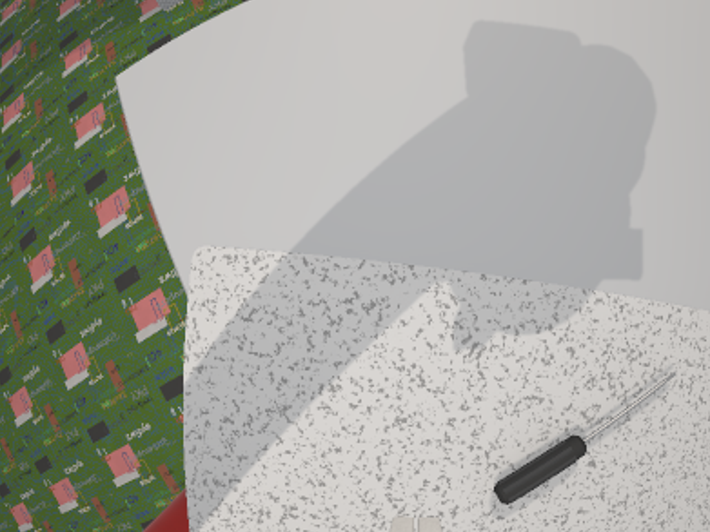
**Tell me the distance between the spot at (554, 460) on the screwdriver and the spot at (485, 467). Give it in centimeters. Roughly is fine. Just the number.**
4

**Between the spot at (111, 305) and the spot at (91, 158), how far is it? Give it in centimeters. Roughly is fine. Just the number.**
45

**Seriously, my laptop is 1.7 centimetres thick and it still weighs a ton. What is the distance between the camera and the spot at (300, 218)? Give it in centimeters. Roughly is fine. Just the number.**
25

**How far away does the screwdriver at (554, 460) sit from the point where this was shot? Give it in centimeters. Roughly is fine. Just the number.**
21

